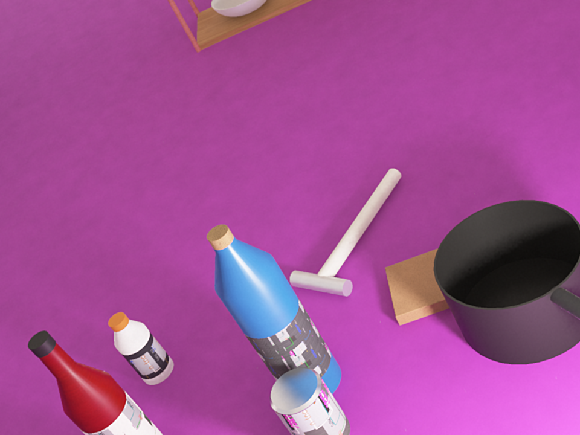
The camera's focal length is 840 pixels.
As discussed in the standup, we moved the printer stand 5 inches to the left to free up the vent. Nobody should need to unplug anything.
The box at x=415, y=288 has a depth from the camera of 49 inches.
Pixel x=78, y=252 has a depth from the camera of 70 inches.
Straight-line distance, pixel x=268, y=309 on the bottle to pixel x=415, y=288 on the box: 11 inches.
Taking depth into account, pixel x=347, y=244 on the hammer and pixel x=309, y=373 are 14 inches apart.
